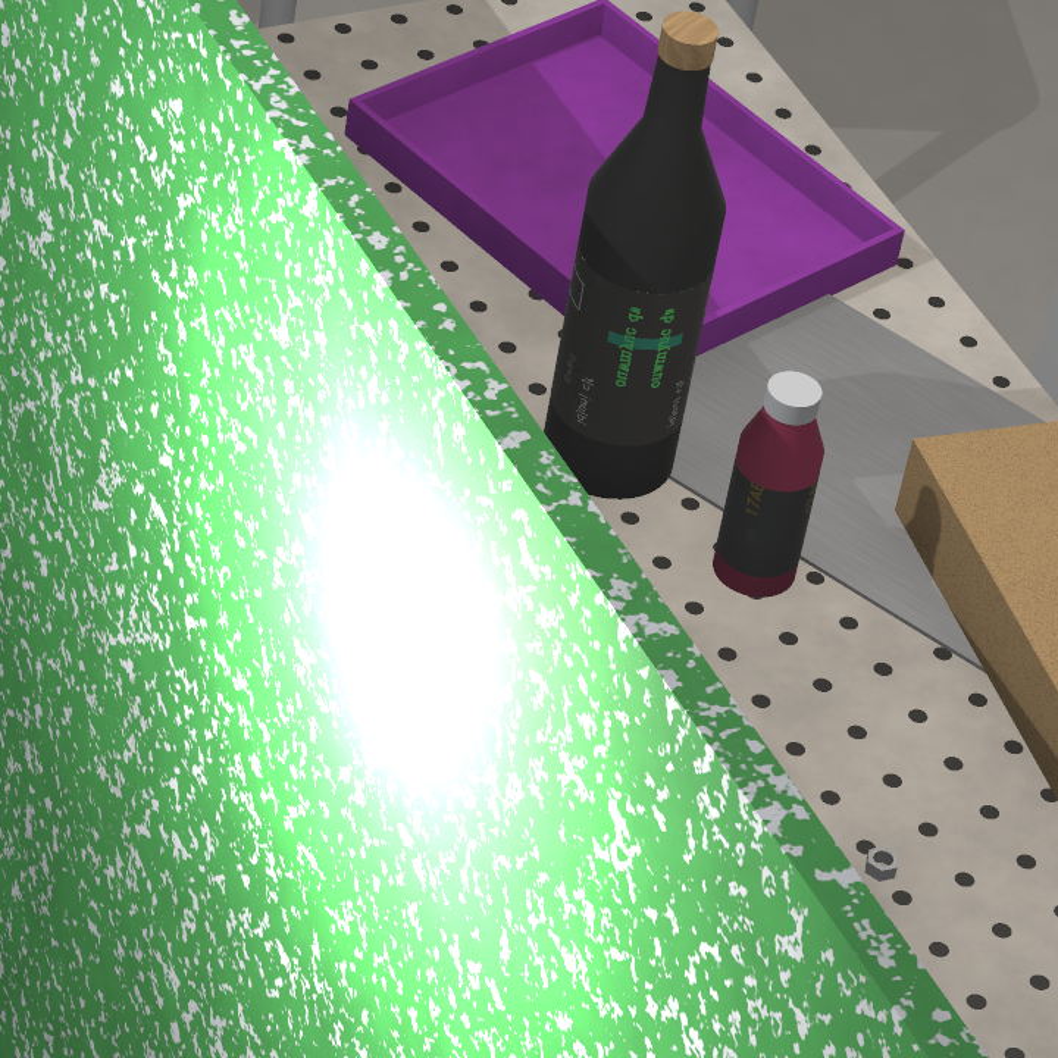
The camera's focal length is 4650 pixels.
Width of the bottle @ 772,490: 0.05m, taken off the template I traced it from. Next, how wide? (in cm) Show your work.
Actual size = 5.0 cm (given)
There's nothing to calculate: the width is 5.0 cm.
